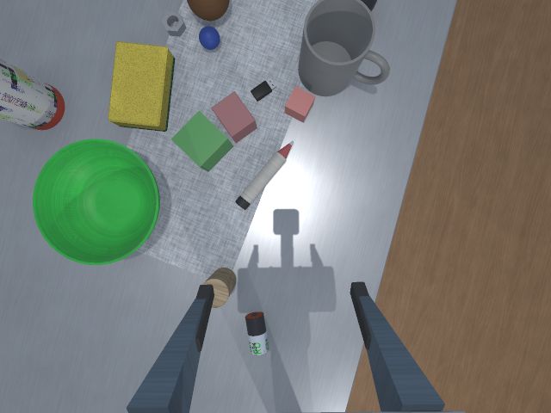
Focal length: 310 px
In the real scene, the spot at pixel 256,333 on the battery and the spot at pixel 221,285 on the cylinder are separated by 10 cm, point to point.
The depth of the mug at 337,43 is 42 cm.
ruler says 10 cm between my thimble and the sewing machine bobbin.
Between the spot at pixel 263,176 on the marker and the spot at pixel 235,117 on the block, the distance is 8 cm.
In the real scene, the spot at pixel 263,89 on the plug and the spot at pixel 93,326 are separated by 41 cm, point to point.
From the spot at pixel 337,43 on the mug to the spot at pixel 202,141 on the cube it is 23 cm.
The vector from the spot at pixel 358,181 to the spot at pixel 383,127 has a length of 8 cm.
